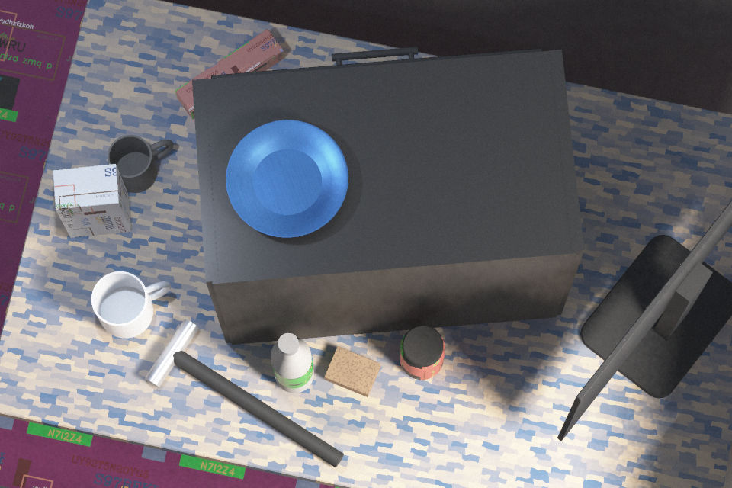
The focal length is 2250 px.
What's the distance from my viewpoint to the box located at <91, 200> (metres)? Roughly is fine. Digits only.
3.3
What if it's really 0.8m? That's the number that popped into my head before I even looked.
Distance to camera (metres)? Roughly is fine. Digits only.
3.3
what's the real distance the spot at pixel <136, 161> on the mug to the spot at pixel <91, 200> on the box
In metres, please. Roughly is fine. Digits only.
0.2
